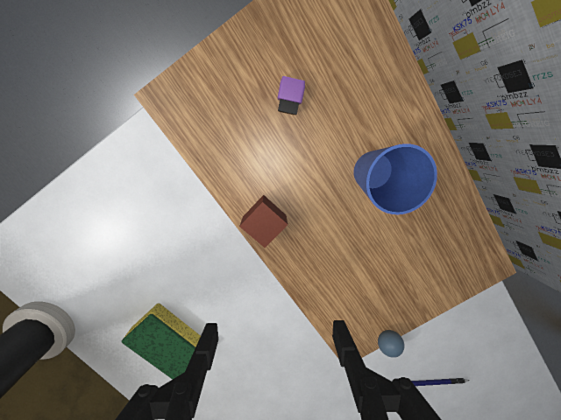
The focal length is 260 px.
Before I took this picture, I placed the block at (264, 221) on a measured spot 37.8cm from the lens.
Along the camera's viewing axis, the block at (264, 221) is 37.8cm out.
